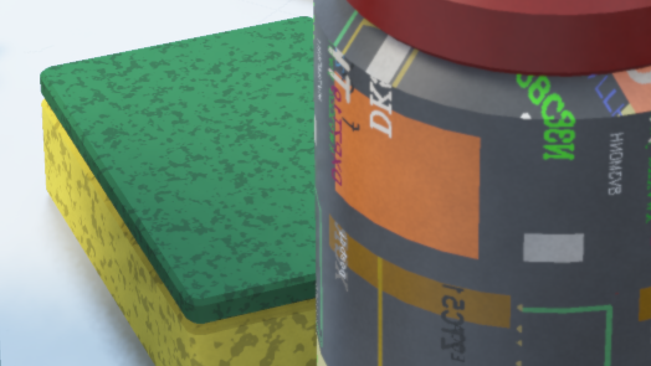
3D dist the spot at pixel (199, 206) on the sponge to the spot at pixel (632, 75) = 166 millimetres
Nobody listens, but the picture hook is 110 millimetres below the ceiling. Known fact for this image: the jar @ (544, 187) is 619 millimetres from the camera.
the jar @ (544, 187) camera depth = 619 millimetres
